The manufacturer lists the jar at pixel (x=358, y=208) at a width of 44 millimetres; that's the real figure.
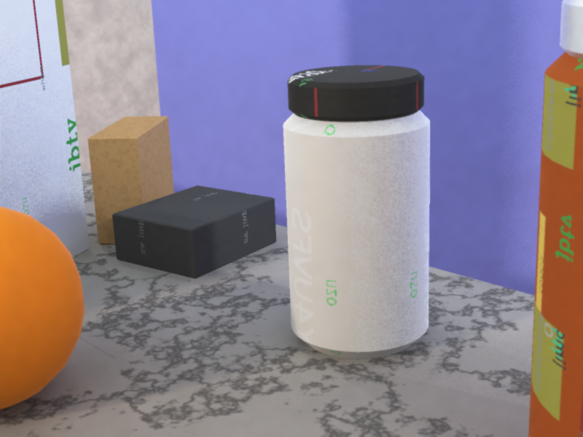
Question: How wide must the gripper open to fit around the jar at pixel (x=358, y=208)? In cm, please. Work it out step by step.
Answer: True span ~ 4.4 cm (your figure)
Answer: 4.4 cm
